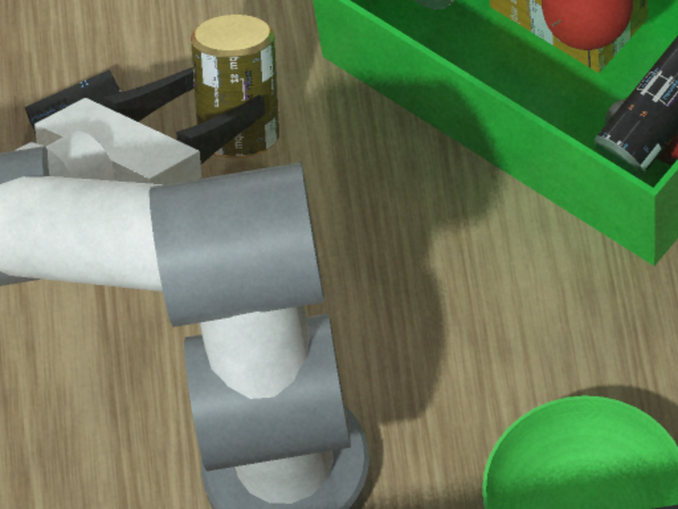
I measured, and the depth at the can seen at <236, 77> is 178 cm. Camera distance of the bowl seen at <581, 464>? 172 cm
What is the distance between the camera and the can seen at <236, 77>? 178 cm
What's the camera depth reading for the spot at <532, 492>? 171 cm
